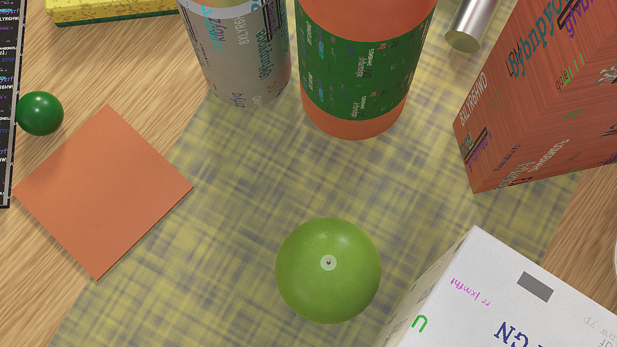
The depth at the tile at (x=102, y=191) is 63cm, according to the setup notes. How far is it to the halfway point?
31.5cm
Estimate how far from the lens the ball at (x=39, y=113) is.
61.6cm
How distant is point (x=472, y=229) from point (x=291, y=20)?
38.6cm
